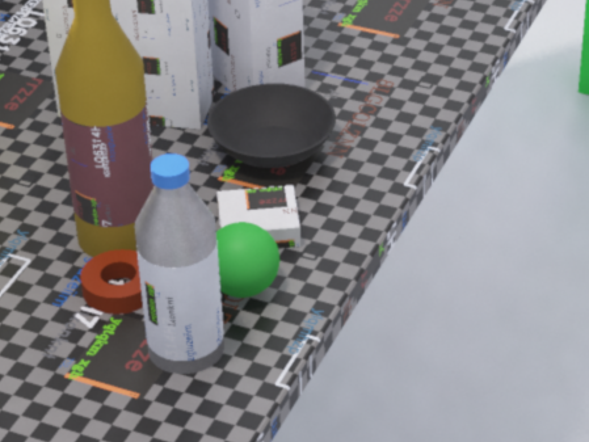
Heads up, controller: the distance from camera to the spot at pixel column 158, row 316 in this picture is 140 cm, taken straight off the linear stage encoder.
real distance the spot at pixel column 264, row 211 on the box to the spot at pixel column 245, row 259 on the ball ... 10 cm
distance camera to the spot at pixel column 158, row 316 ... 140 cm
